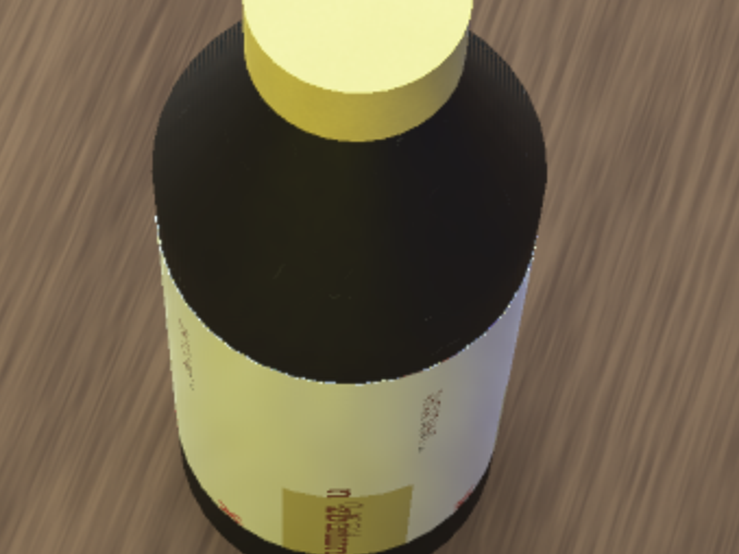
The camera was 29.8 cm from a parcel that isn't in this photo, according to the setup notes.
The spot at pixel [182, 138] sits 36.6 cm from the camera.
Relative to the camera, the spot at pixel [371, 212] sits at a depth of 34.9 cm.
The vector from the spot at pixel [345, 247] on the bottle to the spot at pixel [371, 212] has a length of 0.7 cm.
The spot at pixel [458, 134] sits 35.1 cm from the camera.
